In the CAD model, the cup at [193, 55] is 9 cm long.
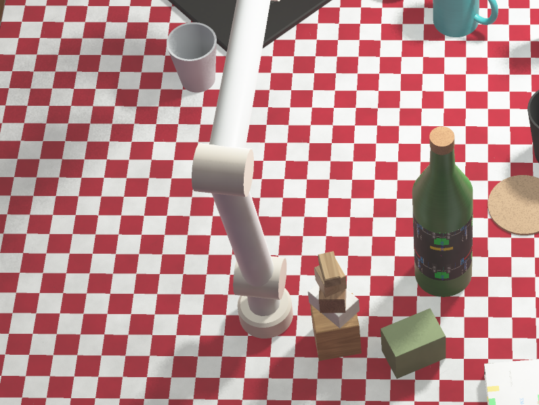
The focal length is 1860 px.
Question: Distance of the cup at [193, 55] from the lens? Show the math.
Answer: True span: about 9.0 cm (given)
Edge pixels: (191, 22), (191, 91)
Apparent span = 91 - 22 = 69 px
Distance from the camera = focal length * true span / apparent span = 1860 * 9.0 / 69 = 242.6 cm
